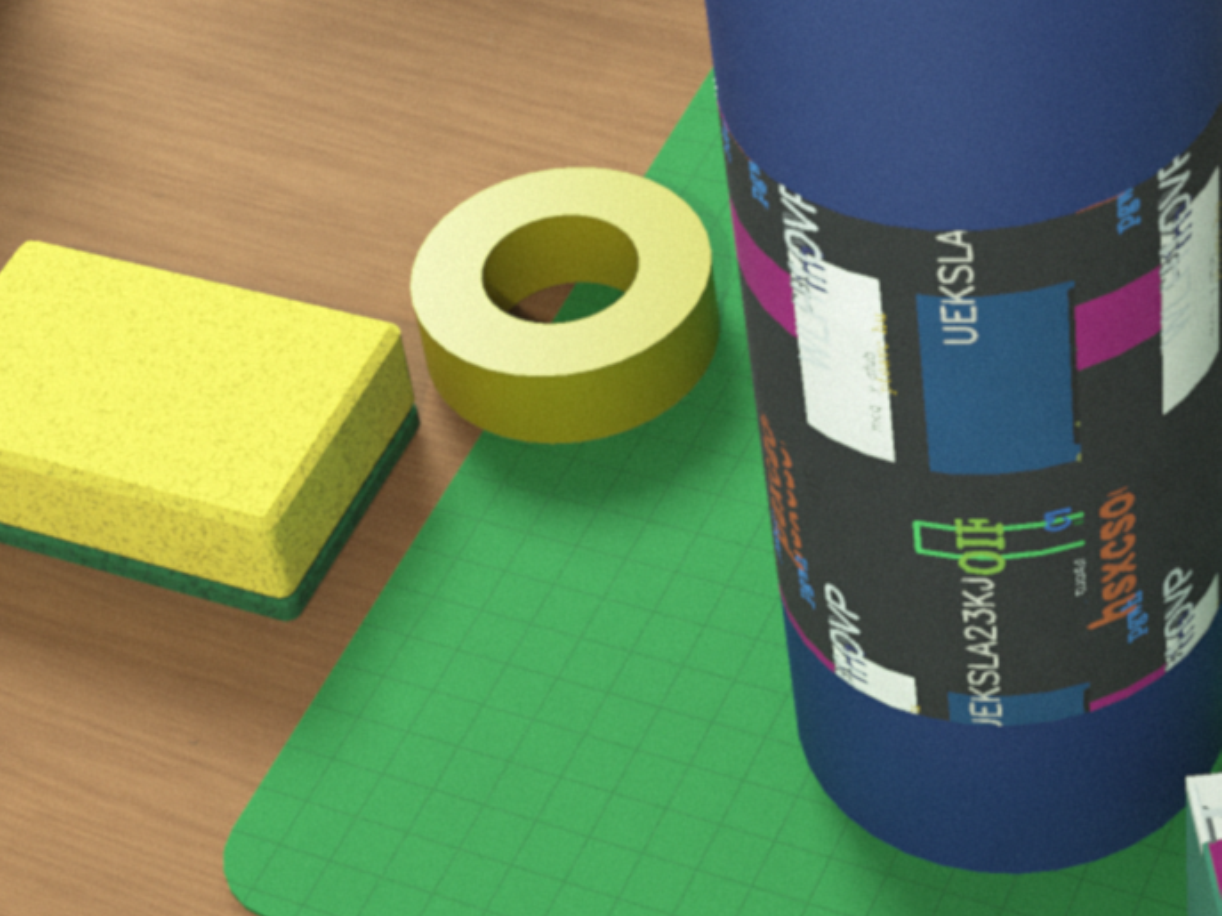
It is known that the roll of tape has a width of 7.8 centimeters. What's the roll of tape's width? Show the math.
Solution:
Physical size ≈ 7.8 cm (from the question)
There's nothing to calculate: the width is 7.8 cm.
